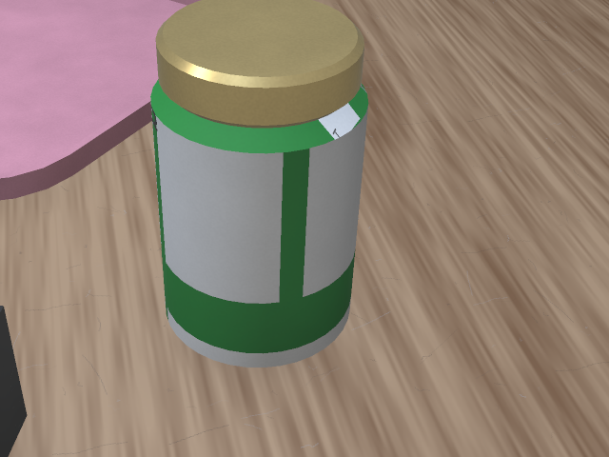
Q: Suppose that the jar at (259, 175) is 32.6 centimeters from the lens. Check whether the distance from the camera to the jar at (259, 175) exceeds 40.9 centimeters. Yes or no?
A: no
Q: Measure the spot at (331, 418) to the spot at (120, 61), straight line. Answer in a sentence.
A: I get 32.9 centimeters.
